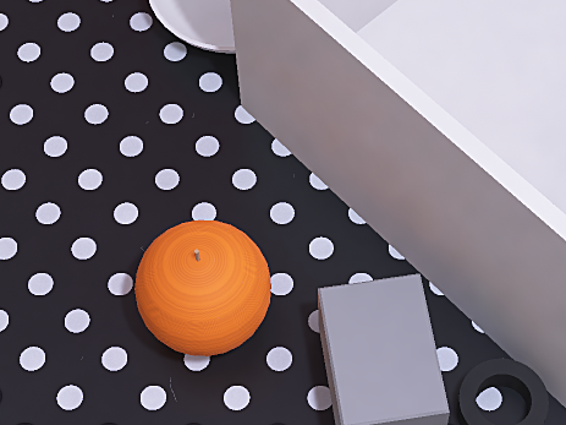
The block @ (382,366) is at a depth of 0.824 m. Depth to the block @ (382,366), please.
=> 0.824 m.
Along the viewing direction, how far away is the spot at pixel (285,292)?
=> 0.909 m.
